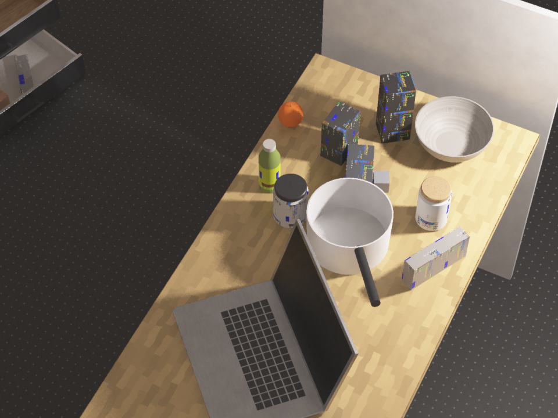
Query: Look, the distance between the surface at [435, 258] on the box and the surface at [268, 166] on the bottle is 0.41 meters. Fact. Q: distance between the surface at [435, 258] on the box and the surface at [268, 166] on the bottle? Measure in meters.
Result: Going straight from the surface at [435, 258] on the box to the surface at [268, 166] on the bottle covers 0.41 meters.
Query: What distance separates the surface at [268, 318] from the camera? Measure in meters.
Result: In camera coordinates, the surface at [268, 318] has a depth of 2.73 meters.
